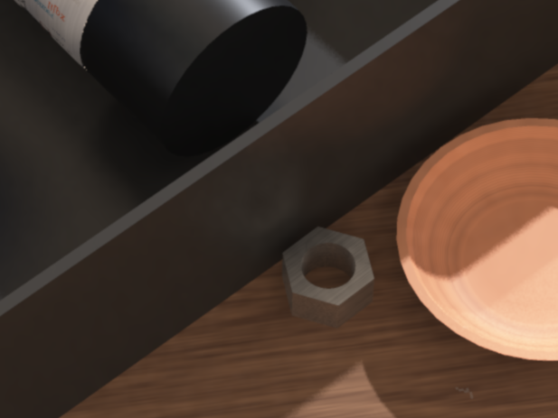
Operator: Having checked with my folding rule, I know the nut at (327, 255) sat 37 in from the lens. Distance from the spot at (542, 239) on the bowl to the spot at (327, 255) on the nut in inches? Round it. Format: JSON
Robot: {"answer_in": 3}
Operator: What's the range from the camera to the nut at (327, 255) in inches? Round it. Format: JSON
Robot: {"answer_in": 37}
